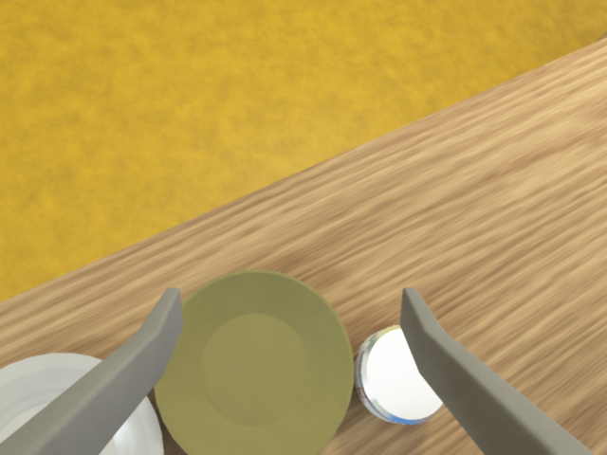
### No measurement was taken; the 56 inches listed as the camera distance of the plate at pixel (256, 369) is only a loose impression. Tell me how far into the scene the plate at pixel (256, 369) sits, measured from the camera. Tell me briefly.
Roughly 16.8 inches from the viewpoint.

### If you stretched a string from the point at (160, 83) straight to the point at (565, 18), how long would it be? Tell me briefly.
~65.2 inches

